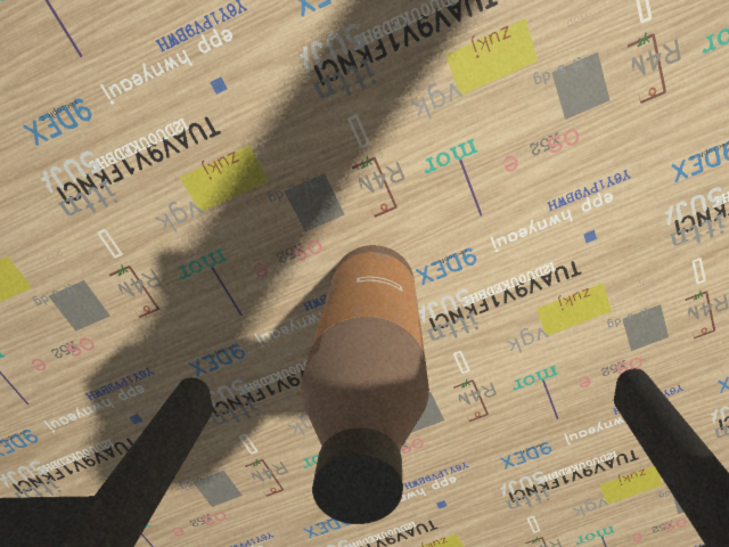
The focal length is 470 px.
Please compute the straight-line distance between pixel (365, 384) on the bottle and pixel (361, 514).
about 4.4 cm
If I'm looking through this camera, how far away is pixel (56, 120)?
about 29.8 cm
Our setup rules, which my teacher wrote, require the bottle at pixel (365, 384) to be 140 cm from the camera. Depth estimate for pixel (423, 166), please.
about 29.6 cm
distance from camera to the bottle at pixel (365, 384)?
about 18.2 cm
